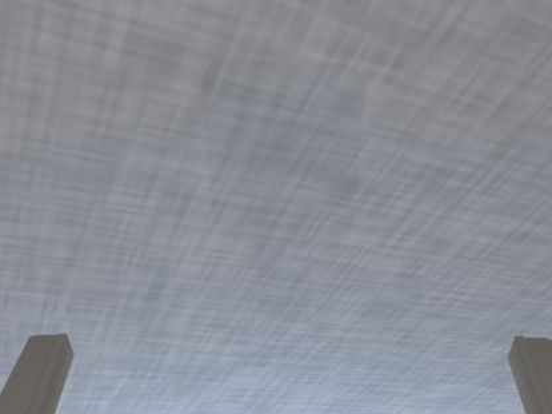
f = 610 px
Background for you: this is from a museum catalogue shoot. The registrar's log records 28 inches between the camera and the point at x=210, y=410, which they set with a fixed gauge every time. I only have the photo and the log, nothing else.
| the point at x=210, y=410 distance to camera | 28 inches. |
